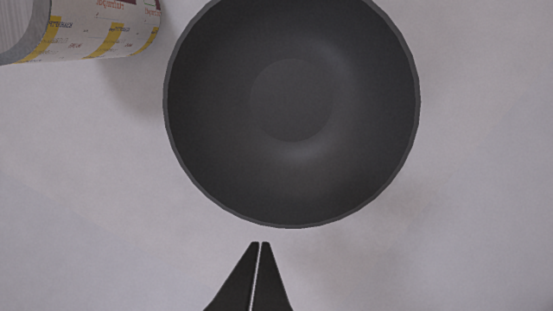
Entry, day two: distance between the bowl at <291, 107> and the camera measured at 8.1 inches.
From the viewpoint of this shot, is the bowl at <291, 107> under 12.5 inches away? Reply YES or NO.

YES

